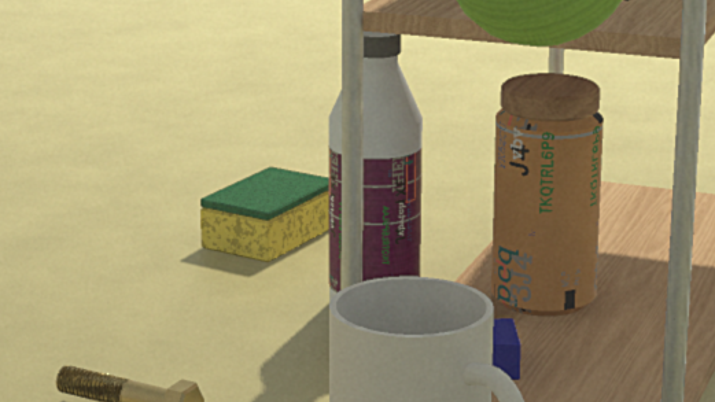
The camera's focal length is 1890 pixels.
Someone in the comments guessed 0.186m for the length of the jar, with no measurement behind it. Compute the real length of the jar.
0.145m
